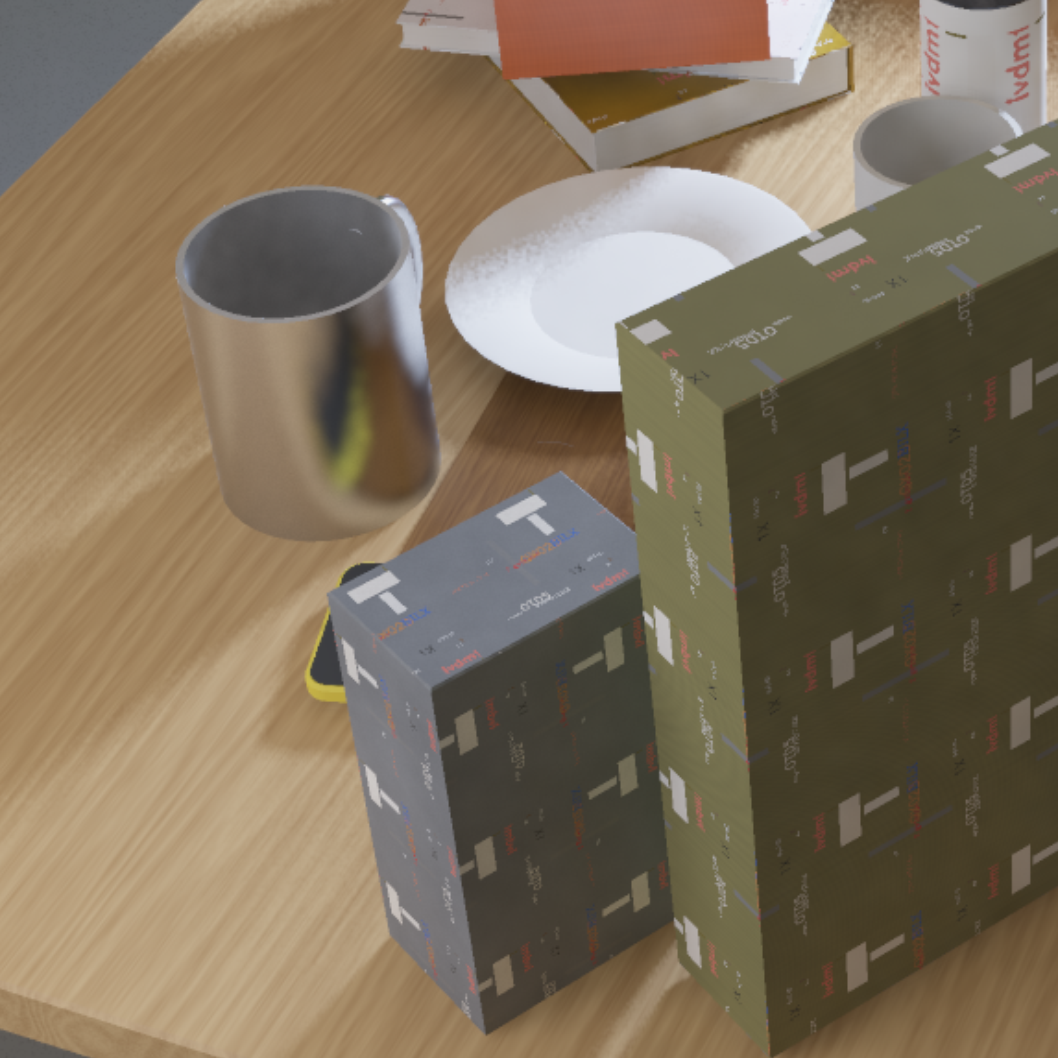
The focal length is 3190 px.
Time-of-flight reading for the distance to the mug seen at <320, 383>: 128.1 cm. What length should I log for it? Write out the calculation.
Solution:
Distance ≈ 128.1 cm (as stated)
Endpoints: (284, 189), (353, 537)
Apparent size = √((353 − 284)² + (537 − 189)²) = 355 px
Real size = distance × apparent size ÷ focal length = 128.1 × 355 ÷ 3190 = 14.3 cm
